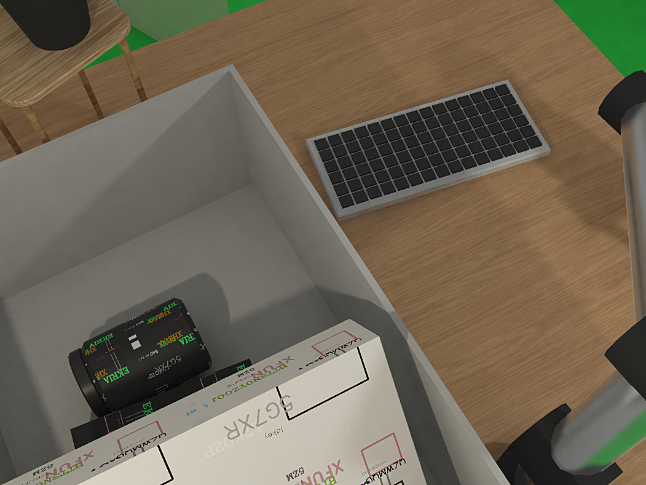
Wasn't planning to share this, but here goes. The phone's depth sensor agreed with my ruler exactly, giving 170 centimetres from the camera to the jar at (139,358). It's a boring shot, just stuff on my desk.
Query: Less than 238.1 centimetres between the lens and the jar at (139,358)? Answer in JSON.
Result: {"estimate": true}
